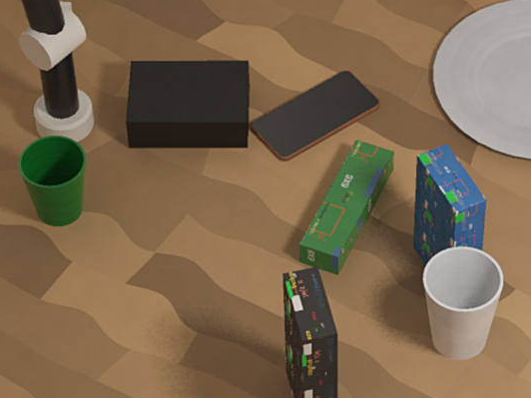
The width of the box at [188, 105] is 14 centimeters.
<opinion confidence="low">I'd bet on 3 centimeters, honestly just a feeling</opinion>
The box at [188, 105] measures 14 centimeters across.
